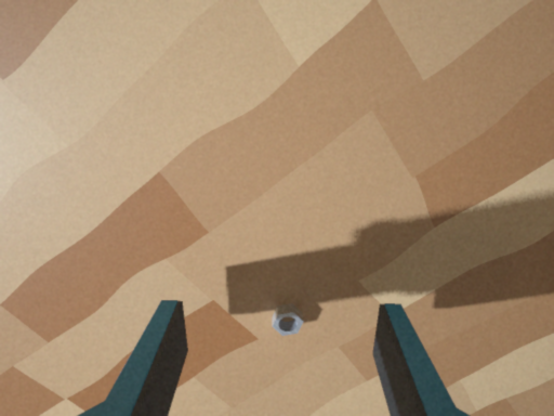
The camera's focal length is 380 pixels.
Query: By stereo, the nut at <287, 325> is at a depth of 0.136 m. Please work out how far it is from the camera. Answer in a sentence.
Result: The depth is 0.136 m.
